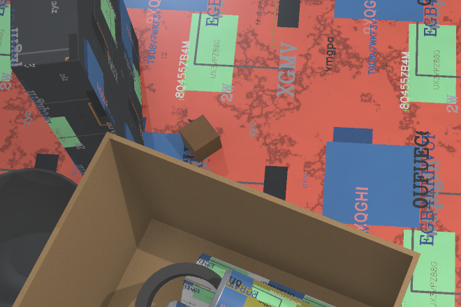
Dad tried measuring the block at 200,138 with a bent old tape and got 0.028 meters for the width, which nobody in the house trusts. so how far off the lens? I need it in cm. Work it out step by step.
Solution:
Physical size ≈ 3.6 cm
Endpoints: (187, 147), (214, 129)
Size in pixels = √((214 − 187)² + (147 − 129)²) = 32 px
Focal length ≈ 870 px
Distance = focal length × physical size / size in pixels = 870 × 3.6 / 32 = 97.9 cm
